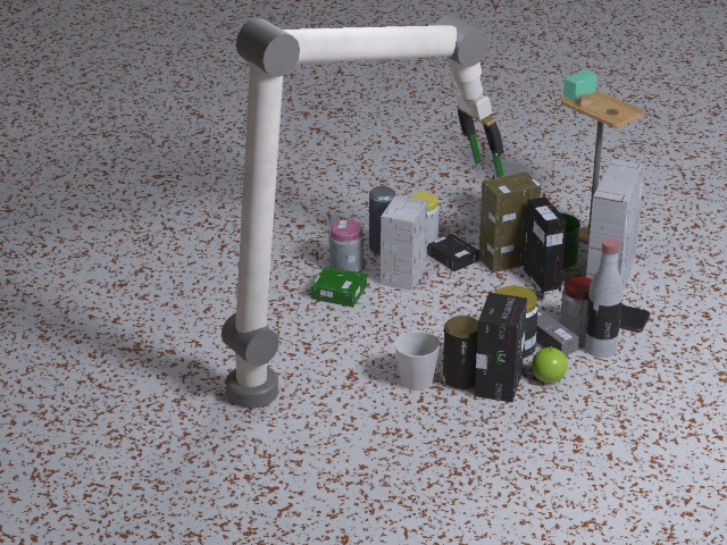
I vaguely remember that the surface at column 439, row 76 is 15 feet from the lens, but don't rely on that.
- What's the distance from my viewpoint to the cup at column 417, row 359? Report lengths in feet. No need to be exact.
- 9 feet
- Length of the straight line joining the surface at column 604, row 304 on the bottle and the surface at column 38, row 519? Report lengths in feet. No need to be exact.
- 3 feet
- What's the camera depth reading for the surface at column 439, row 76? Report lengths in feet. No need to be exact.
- 13 feet
